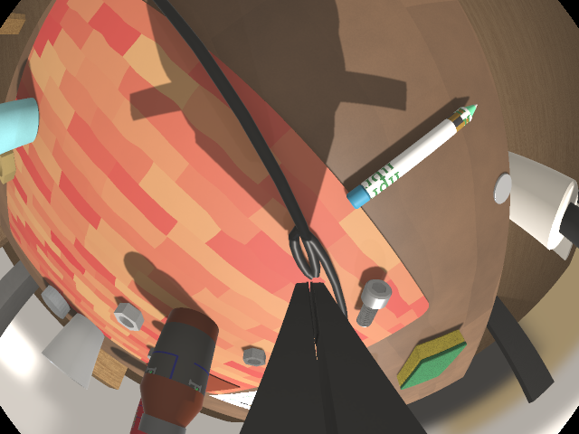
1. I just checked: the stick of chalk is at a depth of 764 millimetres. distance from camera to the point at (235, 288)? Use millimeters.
133 millimetres.
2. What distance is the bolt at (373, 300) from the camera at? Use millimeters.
117 millimetres.
